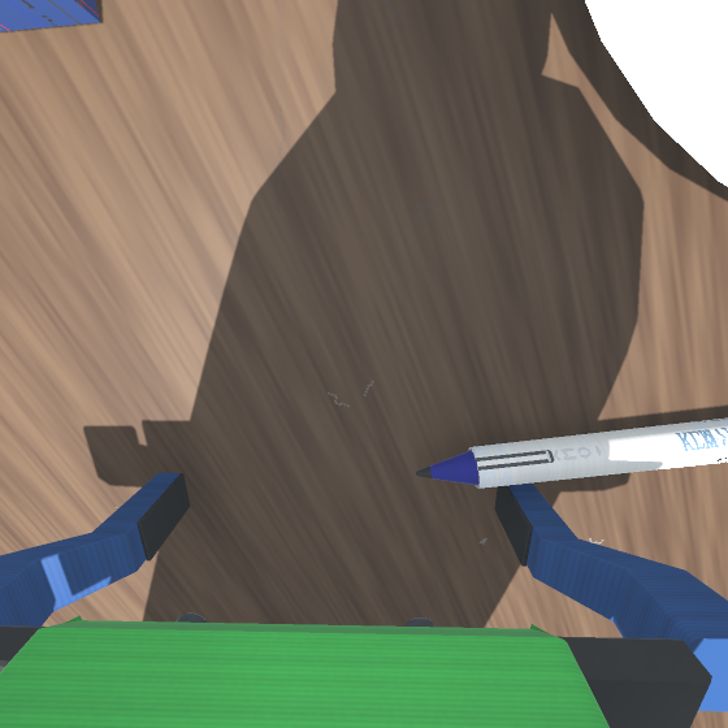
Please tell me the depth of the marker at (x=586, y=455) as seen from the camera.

The marker at (x=586, y=455) sits about 88 mm away.

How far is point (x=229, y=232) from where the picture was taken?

Somewhere near 82 mm.

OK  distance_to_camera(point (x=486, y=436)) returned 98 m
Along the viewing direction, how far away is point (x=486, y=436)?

About 98 mm, going by the photo. Is 98 m a typo?

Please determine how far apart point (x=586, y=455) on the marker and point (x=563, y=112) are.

The distance is about 81 mm.

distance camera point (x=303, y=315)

Around 88 mm.

